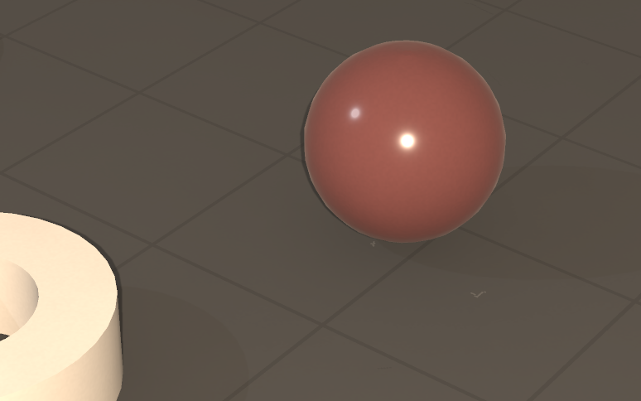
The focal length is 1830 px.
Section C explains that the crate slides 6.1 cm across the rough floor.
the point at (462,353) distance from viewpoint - 36.4 cm.
